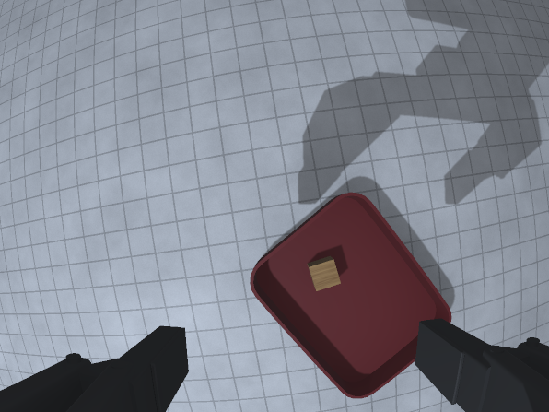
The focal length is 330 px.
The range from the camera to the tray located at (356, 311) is 250 mm.
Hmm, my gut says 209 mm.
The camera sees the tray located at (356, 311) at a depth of 250 mm.
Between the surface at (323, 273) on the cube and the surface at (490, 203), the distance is 166 mm.
